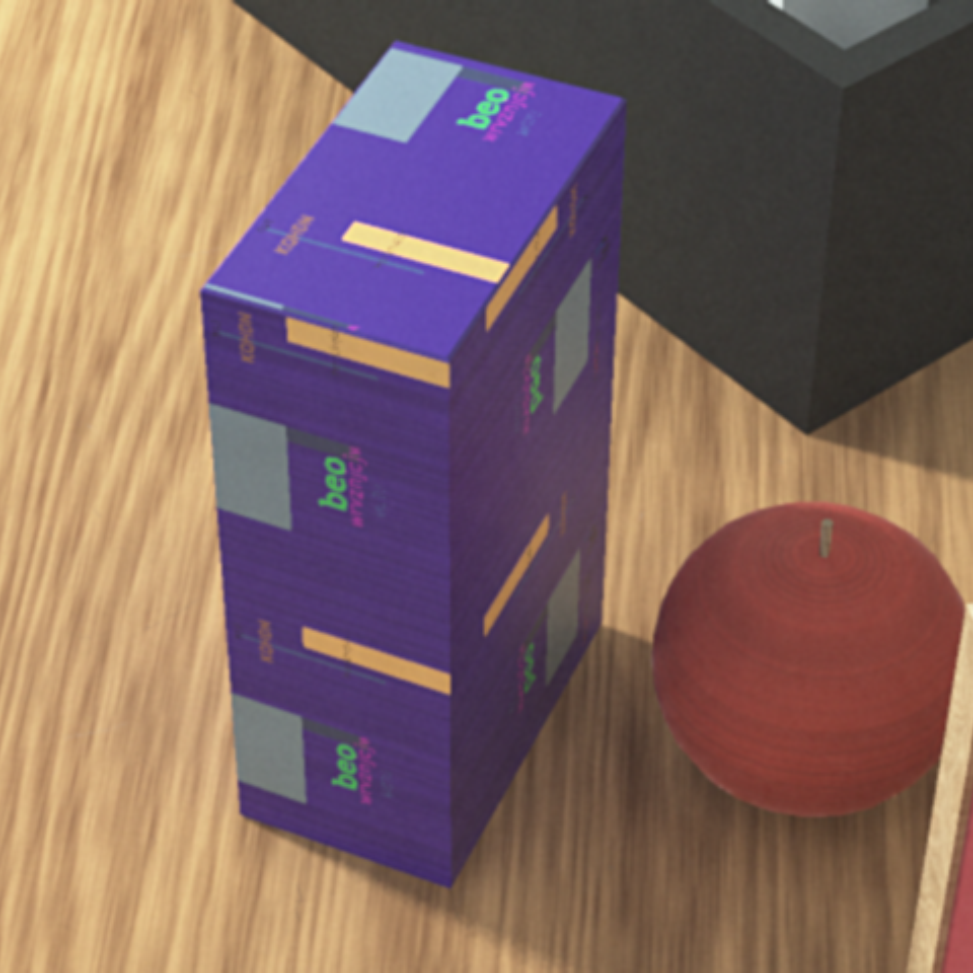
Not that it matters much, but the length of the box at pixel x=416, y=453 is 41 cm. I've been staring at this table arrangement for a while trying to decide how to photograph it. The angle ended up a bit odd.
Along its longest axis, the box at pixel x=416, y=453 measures 41 cm.
